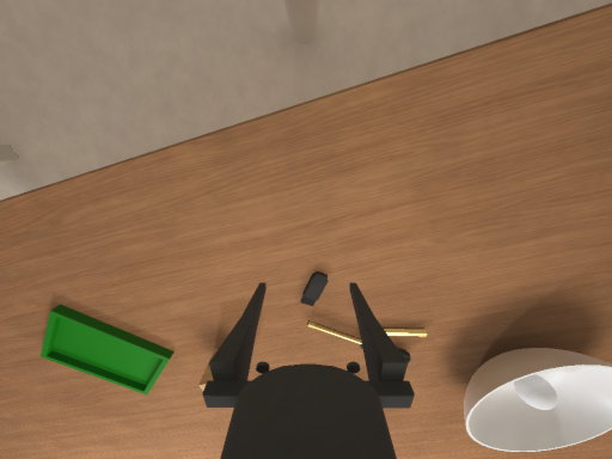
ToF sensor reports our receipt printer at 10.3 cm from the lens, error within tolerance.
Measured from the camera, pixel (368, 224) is 21.9 cm away.
